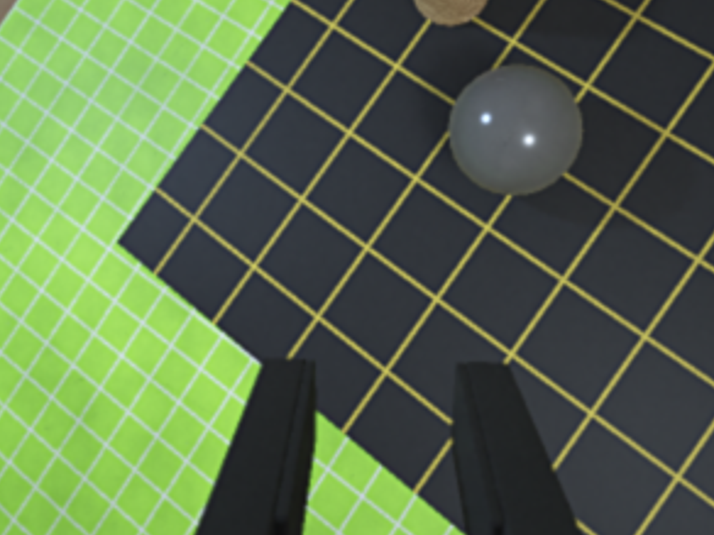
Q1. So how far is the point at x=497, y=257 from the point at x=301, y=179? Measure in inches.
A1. Straight line: 4.9 inches.

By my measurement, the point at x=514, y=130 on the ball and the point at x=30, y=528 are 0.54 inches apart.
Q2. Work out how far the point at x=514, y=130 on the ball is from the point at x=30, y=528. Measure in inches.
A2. It looks closer to 14.5 inches, so I'd double-check that 0.54 inches.

